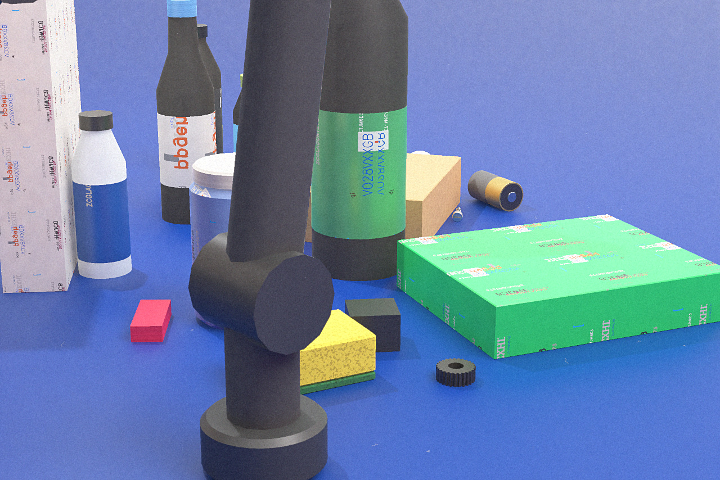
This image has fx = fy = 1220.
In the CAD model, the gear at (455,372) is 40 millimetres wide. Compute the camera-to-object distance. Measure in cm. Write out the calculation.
Actual size = 4.0 cm (your figure)
Edges: (436, 372), (475, 372)
Apparent size = 475 - 436 = 39 px
Depth = focal length * actual size / apparent size = 1220 * 4.0 / 39 = 125.1 cm
